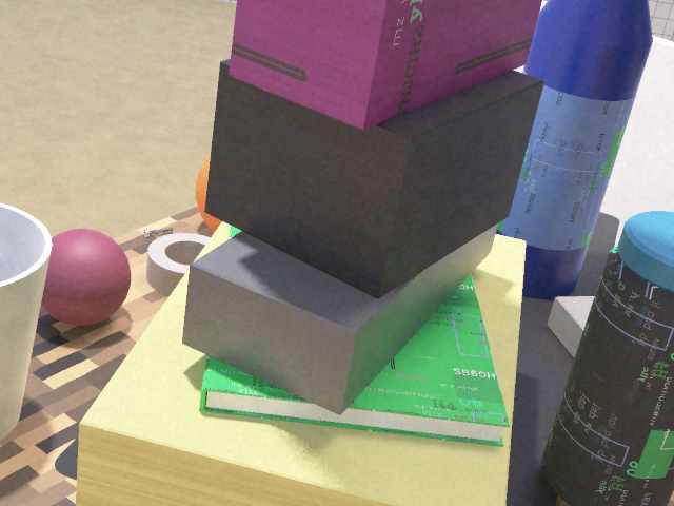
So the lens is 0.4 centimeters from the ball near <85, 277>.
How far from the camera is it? 0.4 centimeters can't be right. It looks like about 56.7 centimeters.
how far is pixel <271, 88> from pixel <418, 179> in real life About 6.6 centimeters.
